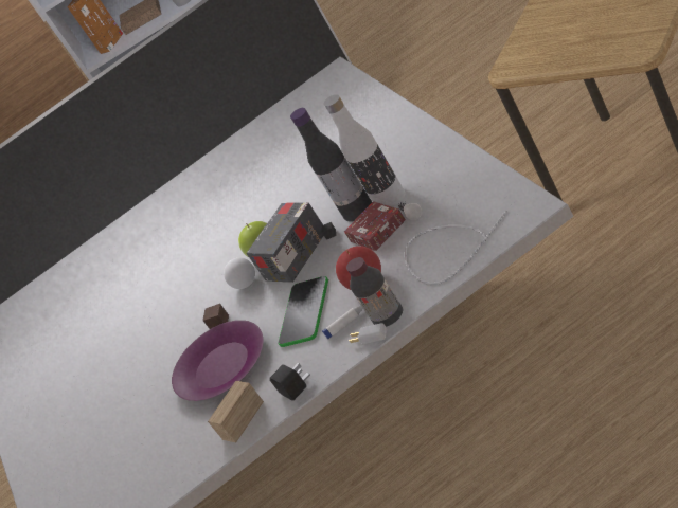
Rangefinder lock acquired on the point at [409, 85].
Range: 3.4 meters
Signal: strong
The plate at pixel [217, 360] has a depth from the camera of 1.8 meters.
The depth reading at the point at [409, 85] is 3.4 meters.
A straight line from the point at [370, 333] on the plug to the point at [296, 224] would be 0.3 meters long.
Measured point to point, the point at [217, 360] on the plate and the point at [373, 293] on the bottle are 0.3 meters apart.
